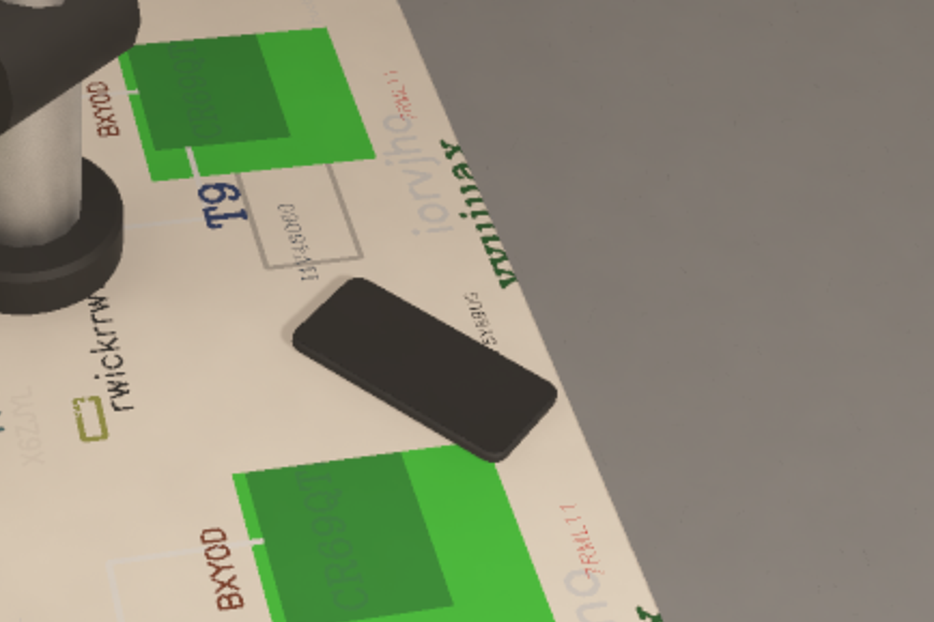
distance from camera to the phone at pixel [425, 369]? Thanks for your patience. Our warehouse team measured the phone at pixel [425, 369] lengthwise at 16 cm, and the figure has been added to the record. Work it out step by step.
Physical span = 16.0 cm (given)
Edges: (319, 308), (530, 429)
Apparent span = √((530 - 319)² + (429 - 308)²) = 243 px
Focal length ≈ 2130 px
Distance = focal length · physical span / apparent span = 2130 · 16.0 / 243 = 140.2 cm
